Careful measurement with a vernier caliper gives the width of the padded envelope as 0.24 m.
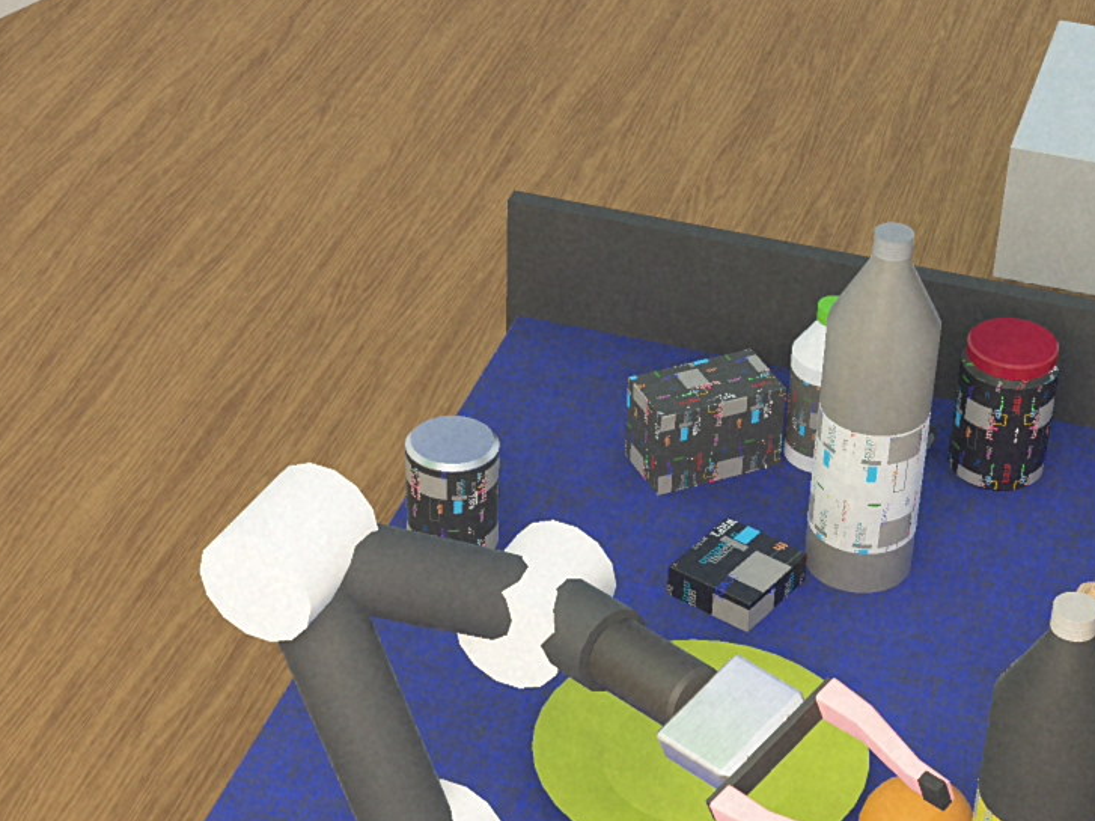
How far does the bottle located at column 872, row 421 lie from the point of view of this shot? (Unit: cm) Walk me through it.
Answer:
Real size ≈ 8.6 cm
Edge pixels: (819, 401), (930, 413)
Size in pixels = sqrt((930 - 819)^2 + (413 - 401)^2) = 112 px
Focal length ≈ 2700 px
Distance = focal length * real size / size in pixels = 2700 * 8.6 / 112 = 207.3 cm
